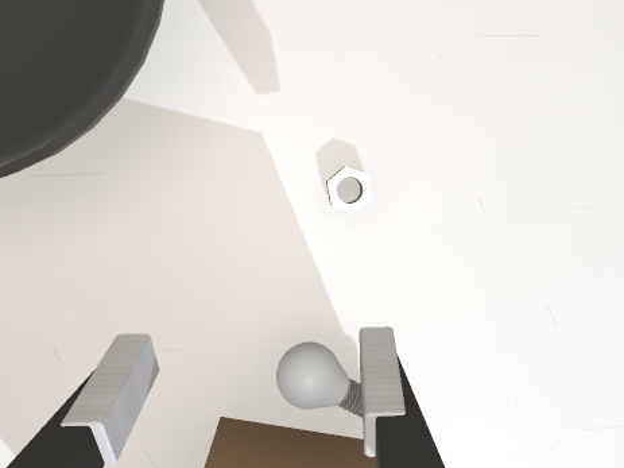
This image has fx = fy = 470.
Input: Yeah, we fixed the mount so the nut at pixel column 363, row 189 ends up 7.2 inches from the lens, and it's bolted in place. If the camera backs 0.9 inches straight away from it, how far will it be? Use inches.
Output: Going by the figure you gave, it's 8.1 inches.
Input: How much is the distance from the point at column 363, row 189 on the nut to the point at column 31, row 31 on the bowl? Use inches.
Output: The vector from the point at column 363, row 189 on the nut to the point at column 31, row 31 on the bowl has a length of 5.1 inches.
